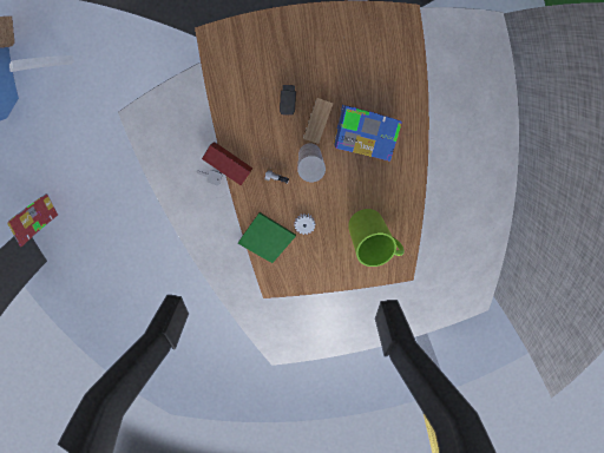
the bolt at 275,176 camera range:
410 millimeters
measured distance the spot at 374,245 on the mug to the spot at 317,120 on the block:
252 millimeters
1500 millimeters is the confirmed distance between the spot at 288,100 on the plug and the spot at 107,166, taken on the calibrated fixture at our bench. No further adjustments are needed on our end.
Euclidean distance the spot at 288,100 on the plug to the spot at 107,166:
1500 millimeters
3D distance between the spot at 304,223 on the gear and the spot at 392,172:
182 millimeters
